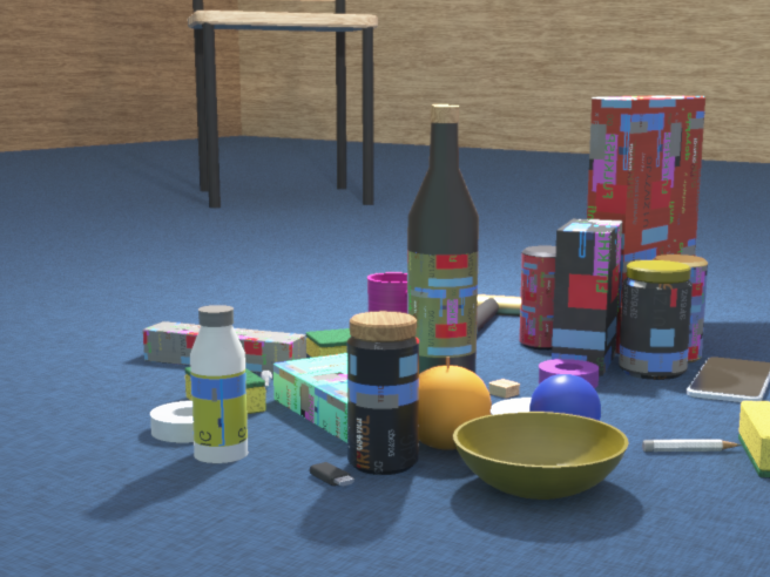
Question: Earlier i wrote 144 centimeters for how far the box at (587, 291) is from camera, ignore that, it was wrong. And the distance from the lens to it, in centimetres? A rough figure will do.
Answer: 127 centimeters

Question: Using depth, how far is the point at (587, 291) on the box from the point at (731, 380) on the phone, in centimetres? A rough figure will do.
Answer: 19 centimeters

